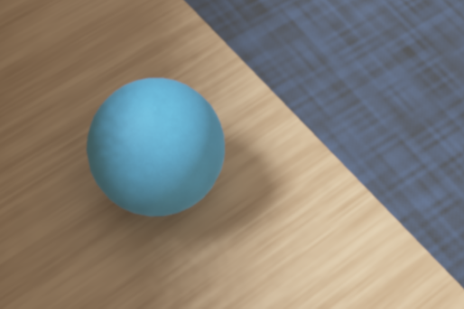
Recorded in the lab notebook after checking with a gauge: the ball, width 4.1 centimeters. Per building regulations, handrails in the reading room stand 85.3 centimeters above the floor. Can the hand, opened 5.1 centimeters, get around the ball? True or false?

True

